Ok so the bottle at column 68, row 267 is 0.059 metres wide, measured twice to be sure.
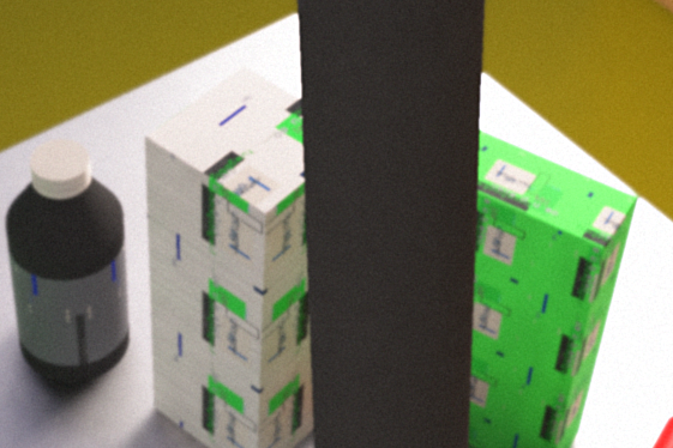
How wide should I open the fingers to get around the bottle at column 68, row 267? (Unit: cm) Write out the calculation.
Physical span ≈ 5.9 cm (given)
There's nothing to calculate: the width is 5.9 cm.
